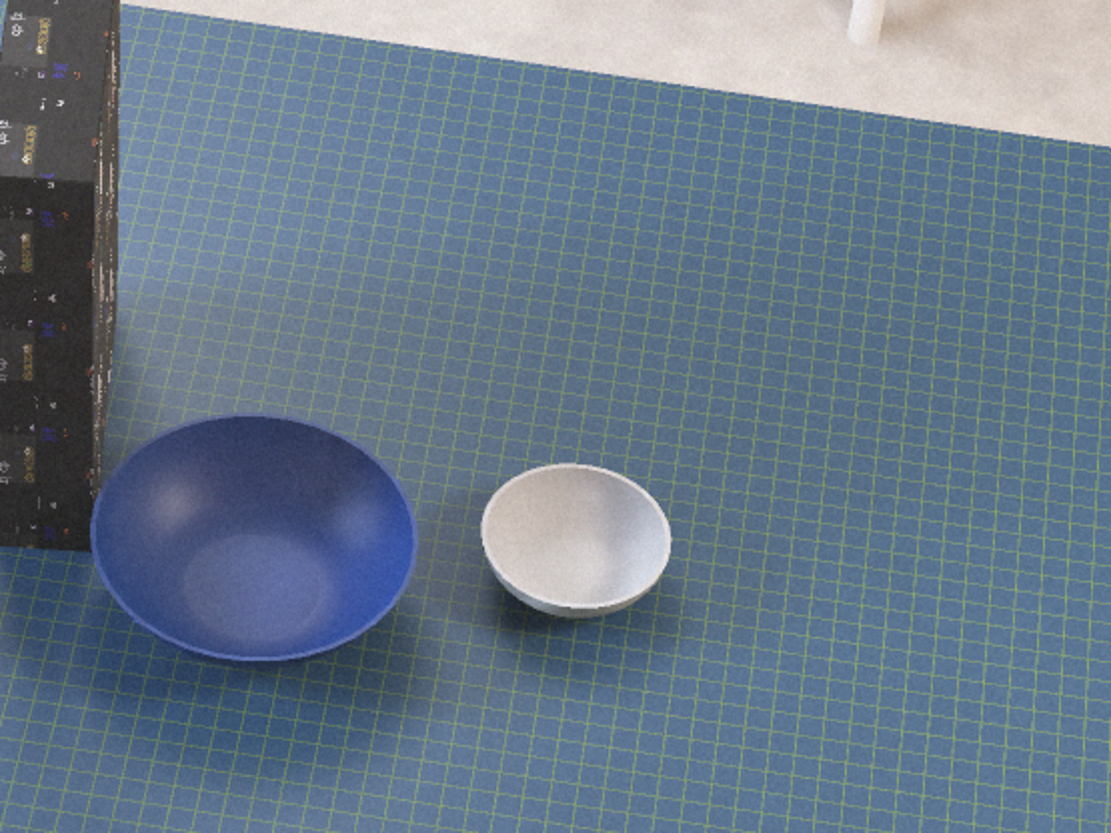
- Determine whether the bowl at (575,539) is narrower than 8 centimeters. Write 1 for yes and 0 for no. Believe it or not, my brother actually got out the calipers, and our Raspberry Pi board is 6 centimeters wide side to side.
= 0
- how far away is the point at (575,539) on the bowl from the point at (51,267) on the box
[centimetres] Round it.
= 38
